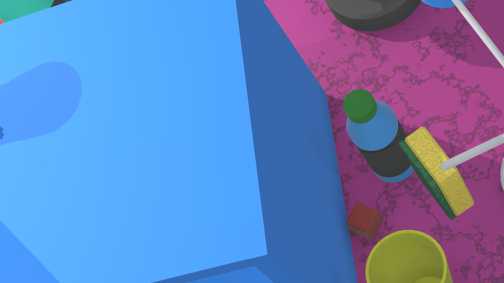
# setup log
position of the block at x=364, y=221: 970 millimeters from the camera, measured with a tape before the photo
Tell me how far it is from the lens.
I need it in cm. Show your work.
Depth ≈ 97.0 cm (as stated)
Answer: 97.0 cm
